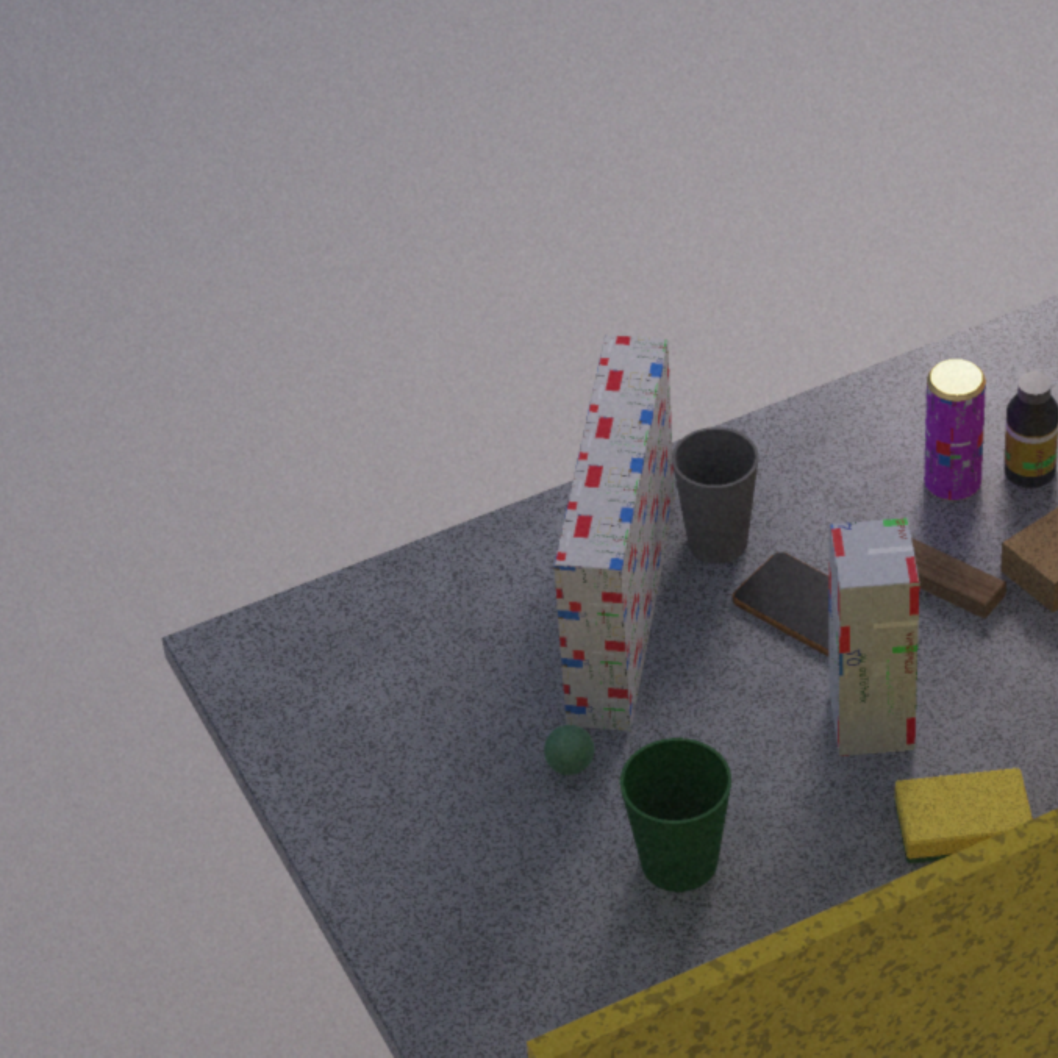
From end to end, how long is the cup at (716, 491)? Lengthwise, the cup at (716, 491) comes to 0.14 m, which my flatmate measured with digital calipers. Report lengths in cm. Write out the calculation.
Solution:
Physical size ≈ 14.0 cm (from the question)
There's nothing to calculate: the length is 14.0 cm.
